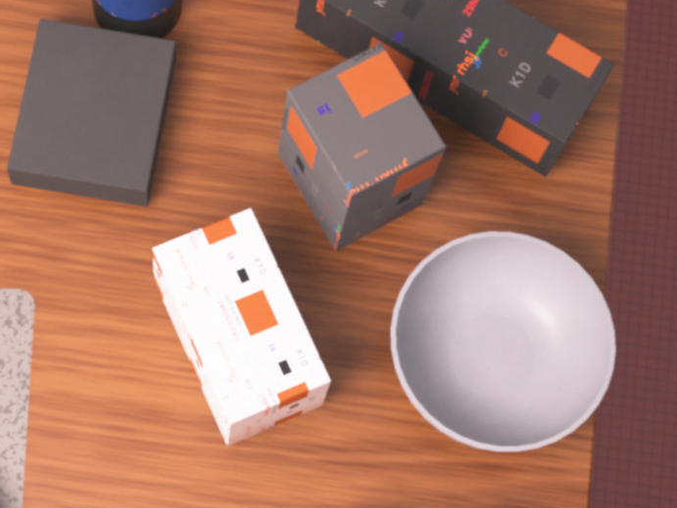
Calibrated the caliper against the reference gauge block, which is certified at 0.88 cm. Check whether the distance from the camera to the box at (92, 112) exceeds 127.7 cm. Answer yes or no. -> No.
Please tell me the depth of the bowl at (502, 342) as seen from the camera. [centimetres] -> 110.4 cm.
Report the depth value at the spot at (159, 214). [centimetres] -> 111.4 cm.
